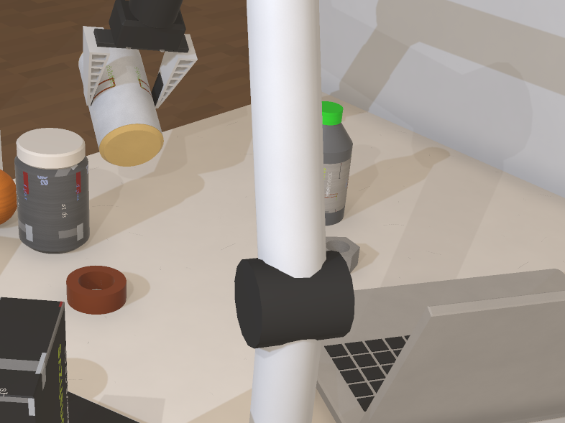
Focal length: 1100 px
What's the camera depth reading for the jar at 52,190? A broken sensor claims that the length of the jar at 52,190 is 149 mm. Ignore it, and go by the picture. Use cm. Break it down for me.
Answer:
Physical size ≈ 11.7 cm
Edge pixels: (50, 127), (54, 253)
Apparent size = sqrt((54 - 50)^2 + (253 - 127)^2) = 126 px
Distance = focal length * physical size / apparent size = 1100 * 11.7 / 126 = 102.1 cm
